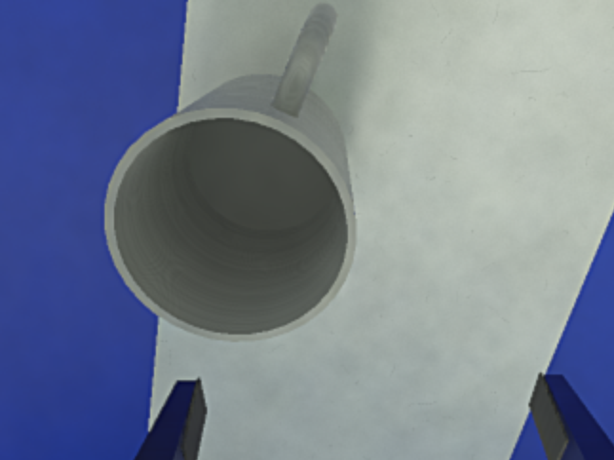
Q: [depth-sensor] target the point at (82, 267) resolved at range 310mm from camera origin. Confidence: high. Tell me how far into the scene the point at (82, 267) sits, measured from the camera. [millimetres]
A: 310mm
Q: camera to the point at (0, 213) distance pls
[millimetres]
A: about 301mm
